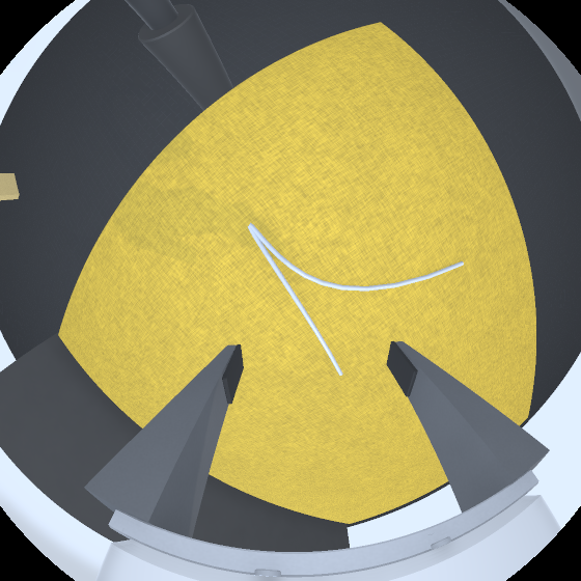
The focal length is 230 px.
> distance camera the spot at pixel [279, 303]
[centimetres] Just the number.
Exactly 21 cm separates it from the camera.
21
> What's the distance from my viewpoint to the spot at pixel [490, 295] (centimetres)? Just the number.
20.6
